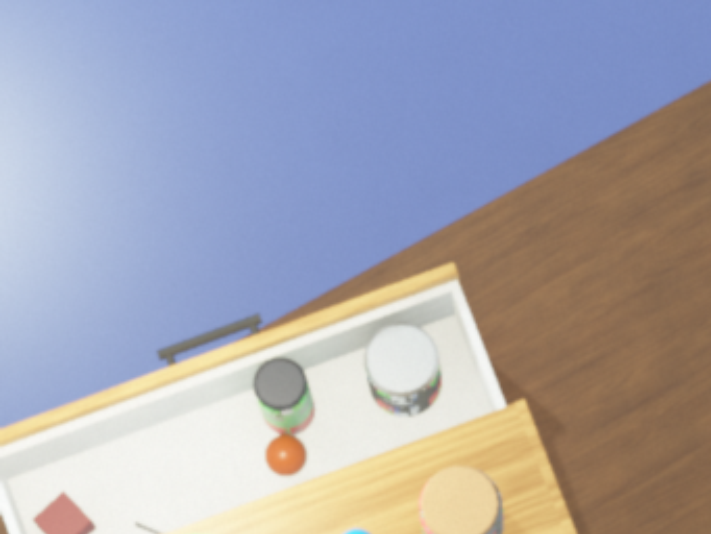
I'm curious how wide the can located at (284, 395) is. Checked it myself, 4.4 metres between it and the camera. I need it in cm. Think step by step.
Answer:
Distance ≈ 440.0 cm, as given
Endpoints: (258, 405), (310, 388)
Size in pixels = sqrt((310 - 258)^2 + (405 - 388)^2) = 55 px
Focal length ≈ 3940 px
Actual size = distance * size in pixels / focal length = 440.0 * 55 / 3940 = 6.1 cm
